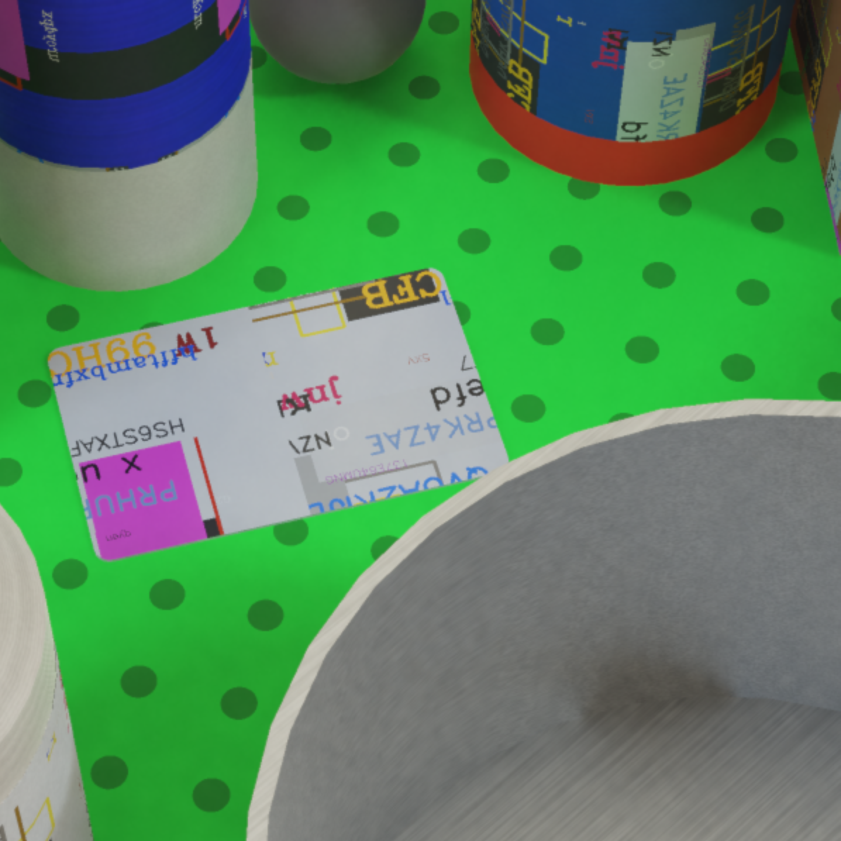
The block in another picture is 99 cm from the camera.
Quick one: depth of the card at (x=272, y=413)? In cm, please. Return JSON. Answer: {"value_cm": 55.2}
